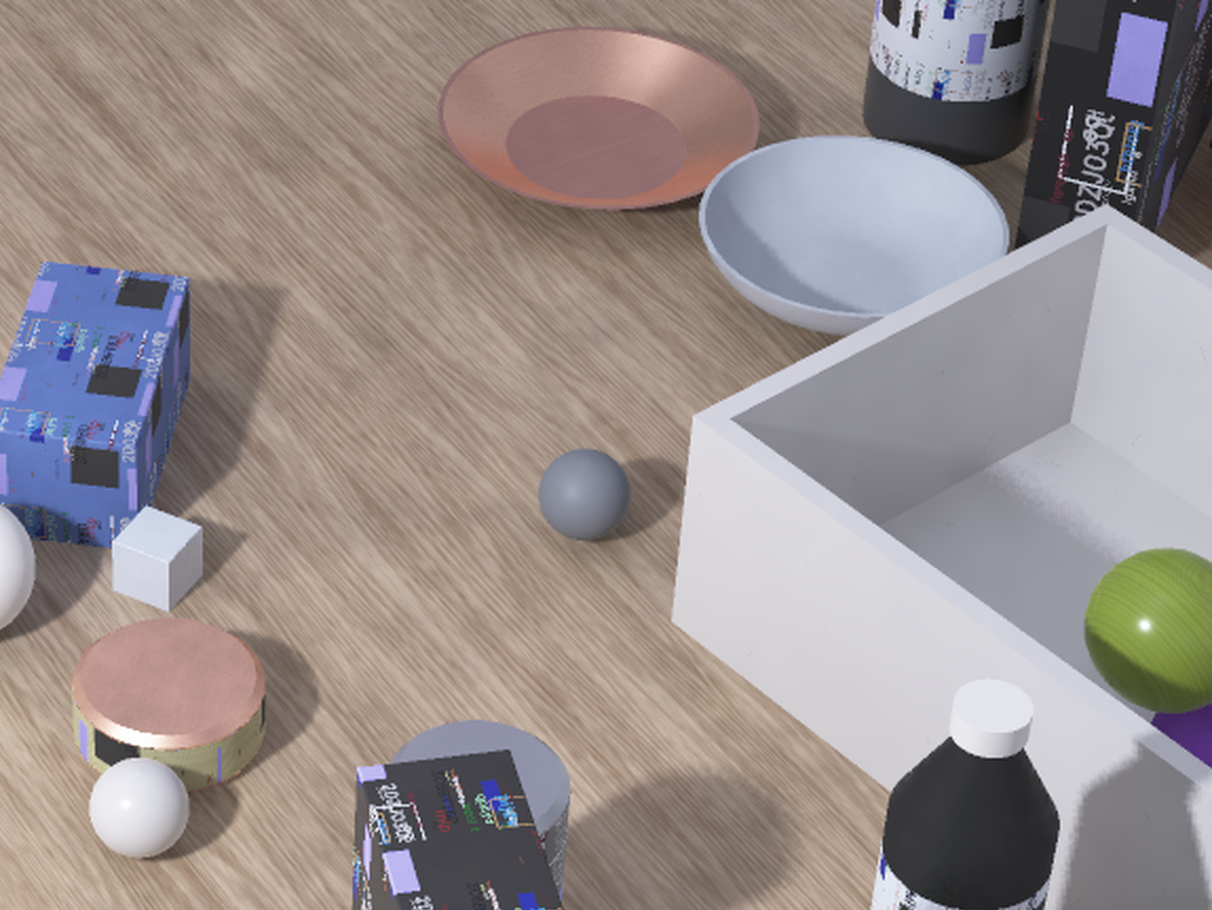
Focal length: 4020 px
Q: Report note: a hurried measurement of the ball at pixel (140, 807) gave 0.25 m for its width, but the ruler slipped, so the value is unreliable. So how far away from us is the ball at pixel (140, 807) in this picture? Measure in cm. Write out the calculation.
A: Real size ≈ 4.1 cm
Edges: (91, 807), (188, 807)
Size in the image = 188 - 91 = 97 px
Depth = focal length × real size / size in the image = 4020 × 4.1 / 97 = 169.9 cm
